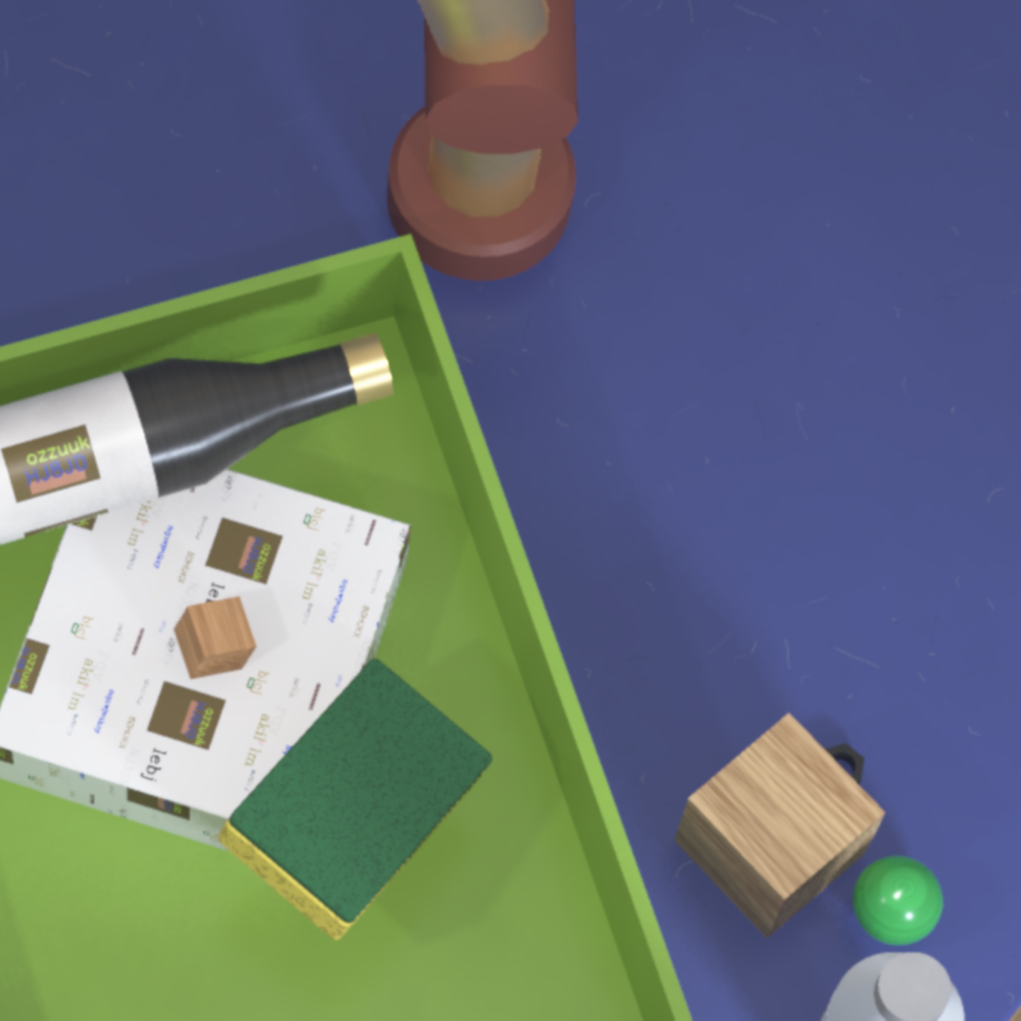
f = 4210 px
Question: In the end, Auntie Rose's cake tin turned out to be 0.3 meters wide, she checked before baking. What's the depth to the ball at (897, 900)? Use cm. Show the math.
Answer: True size ≈ 3.9 cm
Endpoints: (866, 869), (929, 932)
Size in pixels = sqrt((929 - 866)^2 + (932 - 869)^2) = 89 px
Distance = focal length * true size / size in pixels = 4210 * 3.9 / 89 = 184.5 cm
